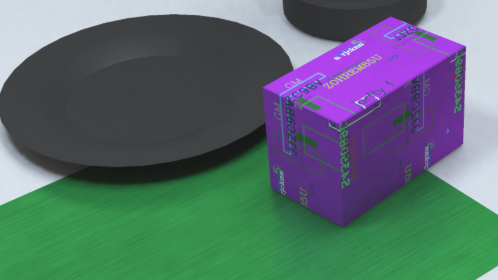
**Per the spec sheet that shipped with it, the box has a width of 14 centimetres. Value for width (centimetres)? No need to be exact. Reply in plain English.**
14 centimetres, going by the figure you gave.

